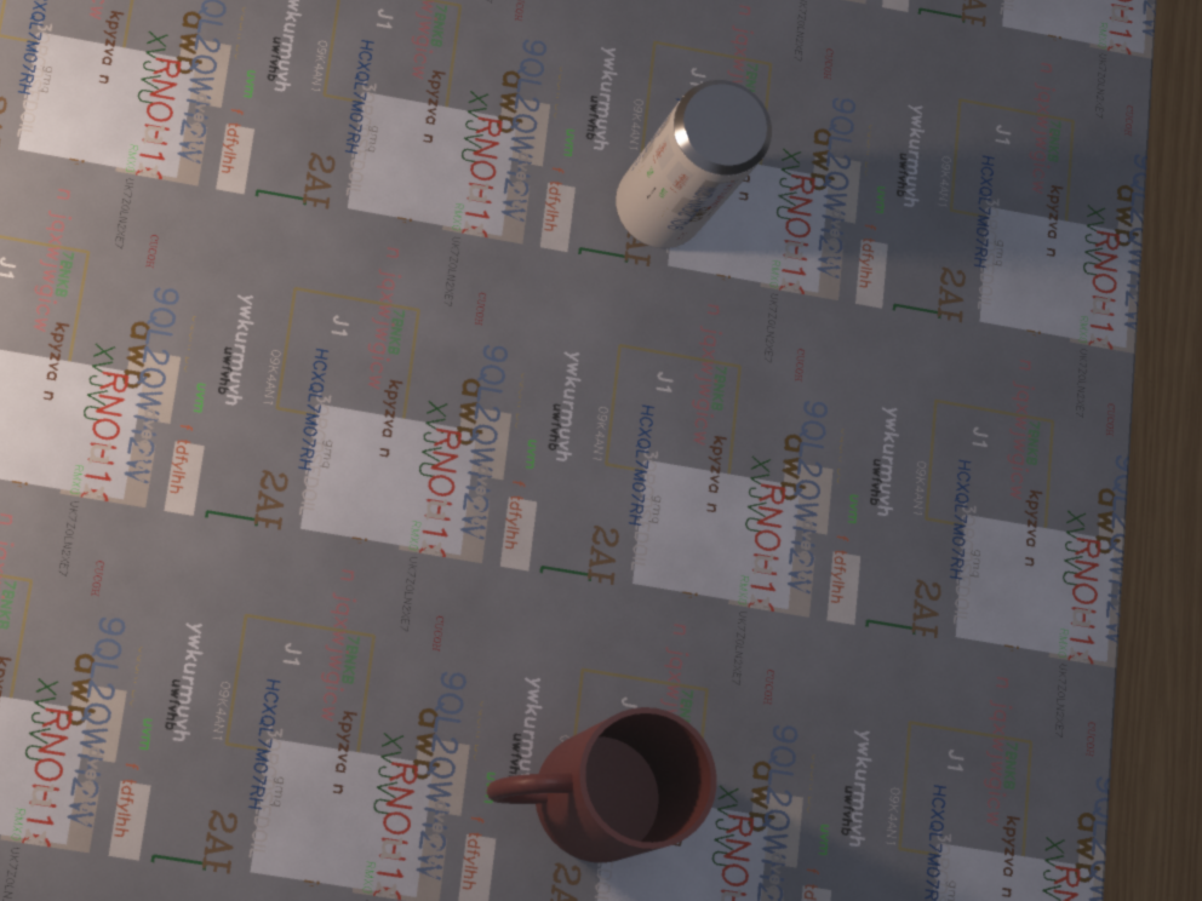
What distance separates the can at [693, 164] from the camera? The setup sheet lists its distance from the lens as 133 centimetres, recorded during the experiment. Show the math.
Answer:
Distance from the camera = 133.0 cm (as stated)
Answer: 133.0 cm
